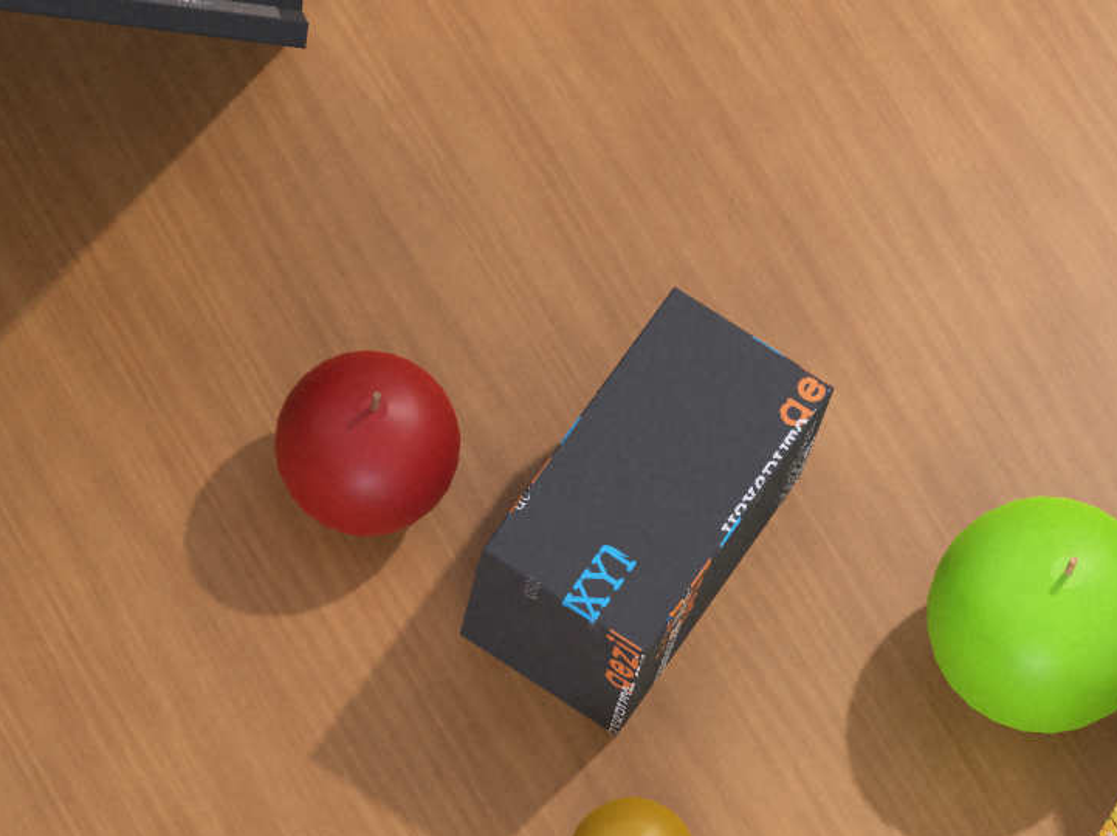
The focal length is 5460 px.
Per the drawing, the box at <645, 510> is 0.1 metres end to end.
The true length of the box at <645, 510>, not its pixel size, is 0.1 metres.
